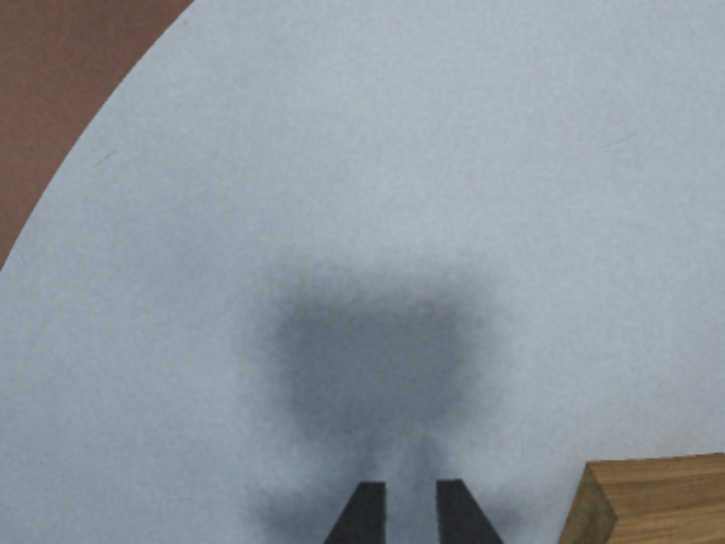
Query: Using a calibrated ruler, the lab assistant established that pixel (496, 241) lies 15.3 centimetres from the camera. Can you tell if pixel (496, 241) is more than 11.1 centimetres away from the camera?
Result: yes
